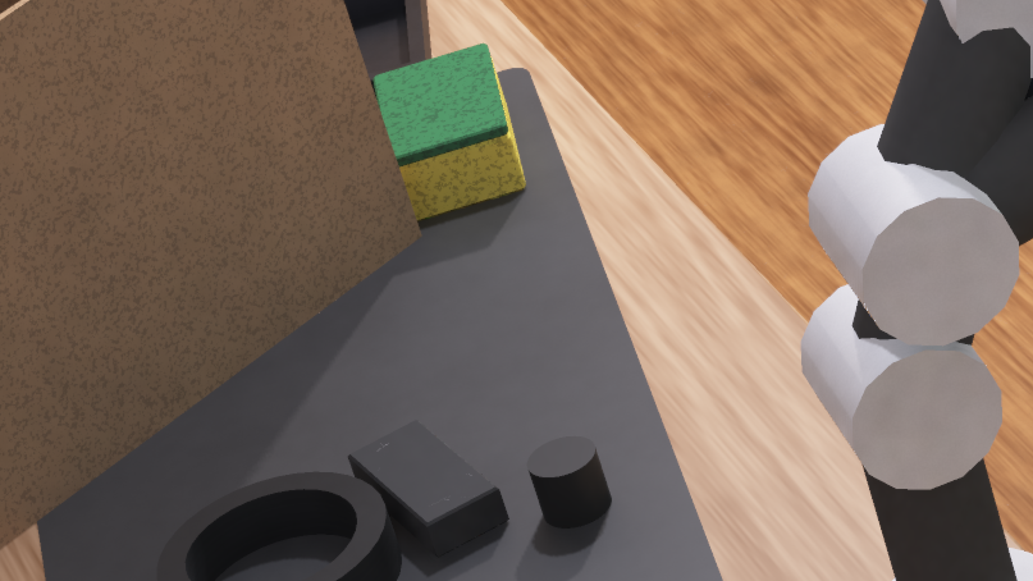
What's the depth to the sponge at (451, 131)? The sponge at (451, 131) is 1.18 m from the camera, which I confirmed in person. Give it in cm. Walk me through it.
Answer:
Depth = 118.0 cm (given)
So the depth is 118.0 cm.
